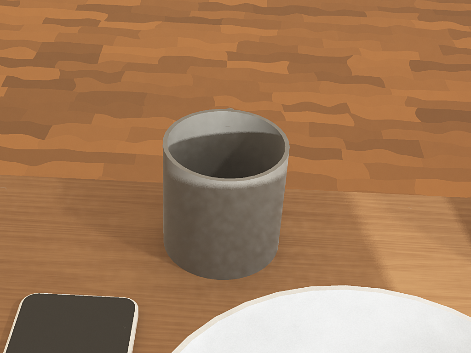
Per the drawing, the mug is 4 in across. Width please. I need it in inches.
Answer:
4
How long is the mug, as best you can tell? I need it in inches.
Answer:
6
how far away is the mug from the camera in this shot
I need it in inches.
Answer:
24
